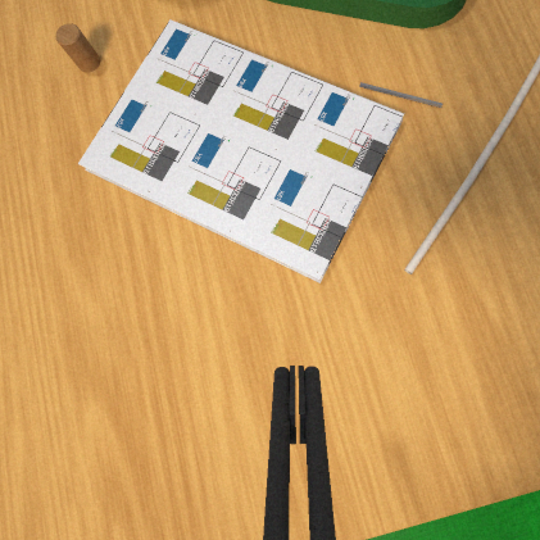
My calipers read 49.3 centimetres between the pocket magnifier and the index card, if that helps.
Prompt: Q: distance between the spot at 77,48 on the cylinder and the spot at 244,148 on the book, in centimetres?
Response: Roughly 13.9 centimetres.

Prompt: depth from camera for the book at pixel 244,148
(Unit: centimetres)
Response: Roughly 31.5 centimetres.

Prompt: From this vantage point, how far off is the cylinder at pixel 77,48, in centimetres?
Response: Roughly 33.5 centimetres.

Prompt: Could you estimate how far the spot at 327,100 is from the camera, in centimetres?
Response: Roughly 31.5 centimetres.

